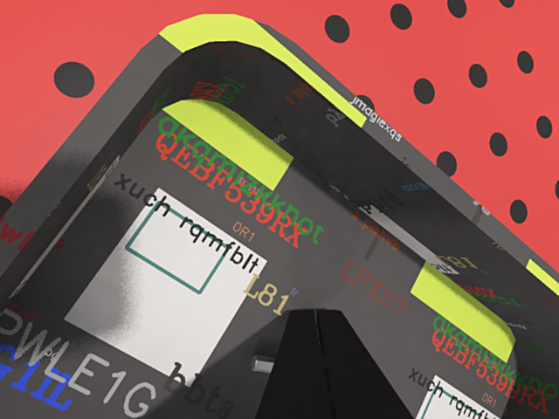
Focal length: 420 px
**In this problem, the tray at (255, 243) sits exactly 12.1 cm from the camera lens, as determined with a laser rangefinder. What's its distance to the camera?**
12.1 cm

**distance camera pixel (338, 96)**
Roughly 9.1 cm

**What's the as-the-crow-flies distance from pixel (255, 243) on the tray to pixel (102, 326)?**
Roughly 4.5 cm

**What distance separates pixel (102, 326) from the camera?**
Roughly 10.5 cm

